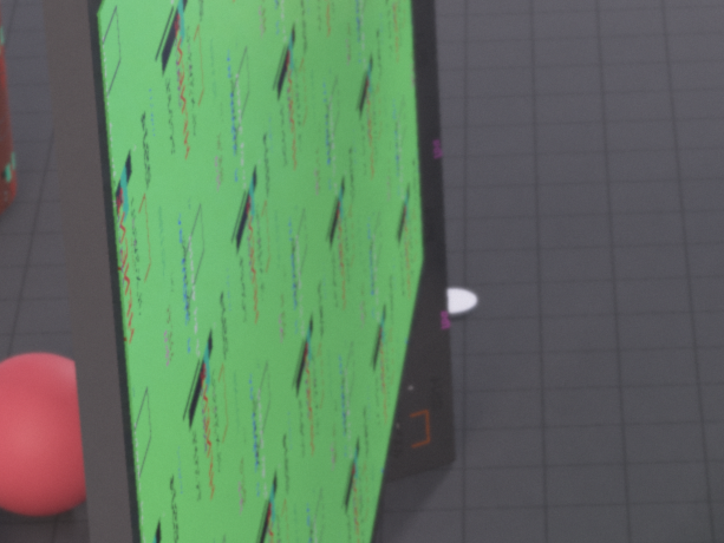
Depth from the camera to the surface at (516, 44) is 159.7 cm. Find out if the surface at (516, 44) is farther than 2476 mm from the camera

no

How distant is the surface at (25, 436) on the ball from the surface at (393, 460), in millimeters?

112 mm

